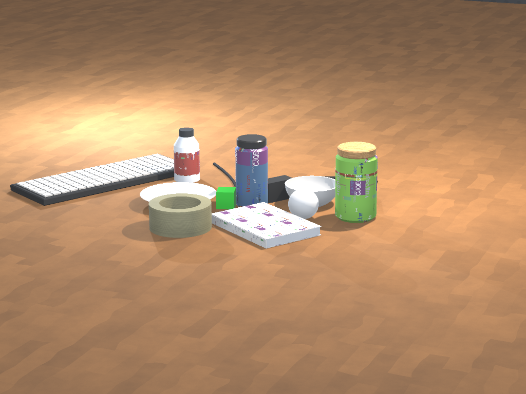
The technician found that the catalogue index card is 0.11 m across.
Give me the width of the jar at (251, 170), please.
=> Around 0.06 m
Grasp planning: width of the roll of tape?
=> Around 0.11 m
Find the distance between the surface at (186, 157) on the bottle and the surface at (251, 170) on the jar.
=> Around 0.23 m
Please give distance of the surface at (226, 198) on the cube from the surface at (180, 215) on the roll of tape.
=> Around 0.18 m
